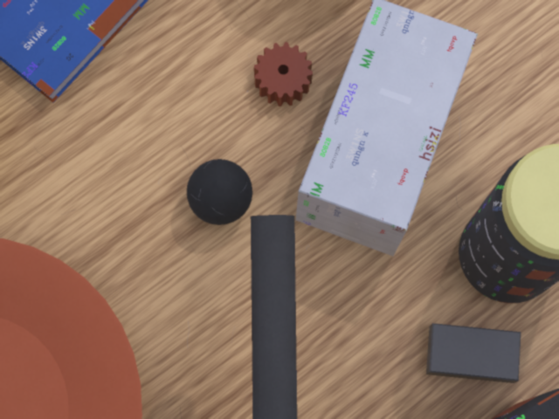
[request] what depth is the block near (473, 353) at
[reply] 682mm
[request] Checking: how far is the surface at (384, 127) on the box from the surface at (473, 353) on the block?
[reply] 144mm
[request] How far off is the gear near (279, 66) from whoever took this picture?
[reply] 721mm
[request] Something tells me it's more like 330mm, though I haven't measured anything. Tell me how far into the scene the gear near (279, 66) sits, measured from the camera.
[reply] 721mm
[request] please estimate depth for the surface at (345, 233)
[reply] 699mm
